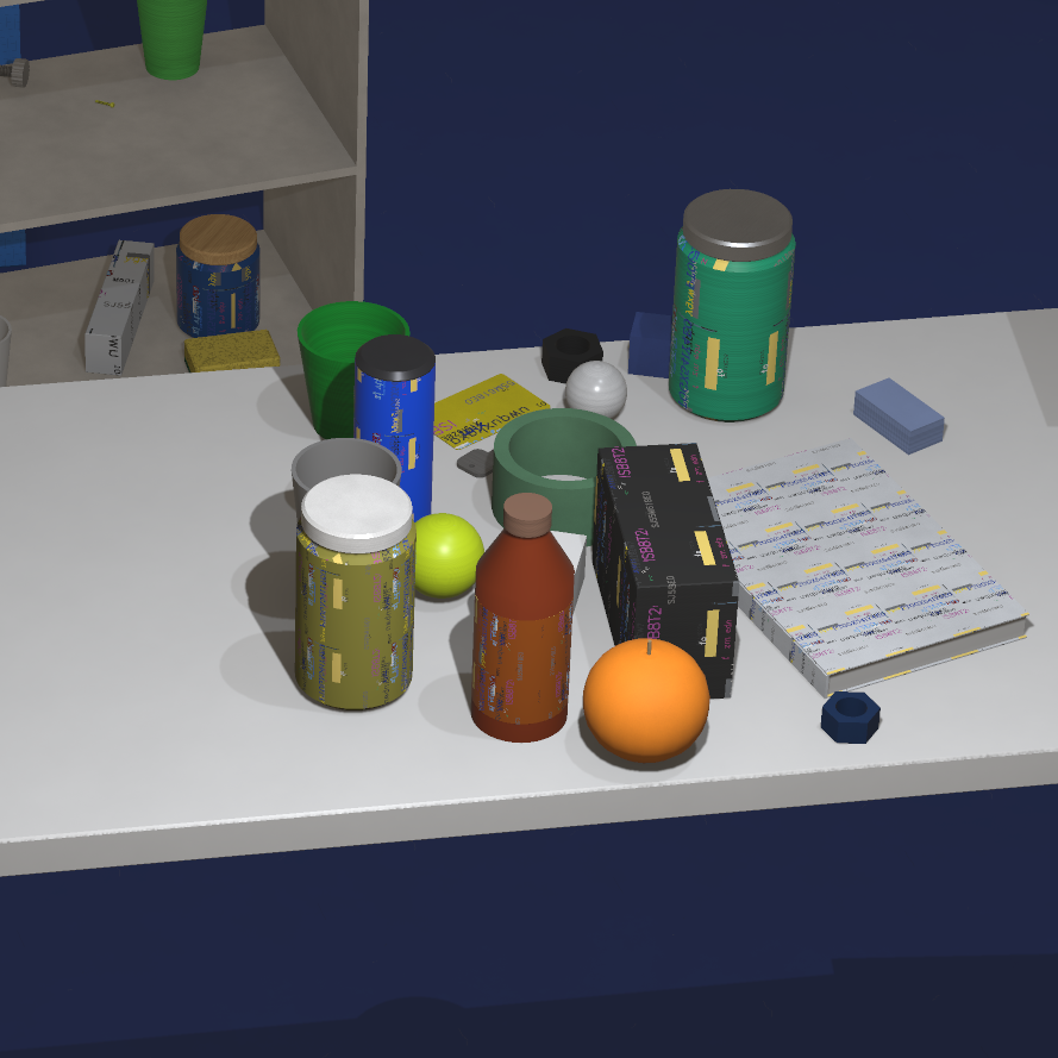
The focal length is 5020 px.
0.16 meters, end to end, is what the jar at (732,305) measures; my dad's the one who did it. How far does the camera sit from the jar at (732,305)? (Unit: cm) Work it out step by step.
Actual size = 16.0 cm (given)
Opposite edges: (725, 422), (739, 189)
Size in the image = sqrt((739 - 725)**2 + (422 - 189)**2) = 233 px
Distance from the camera = focal length * actual size / size in the image = 5020 * 16.0 / 233 = 344.7 cm
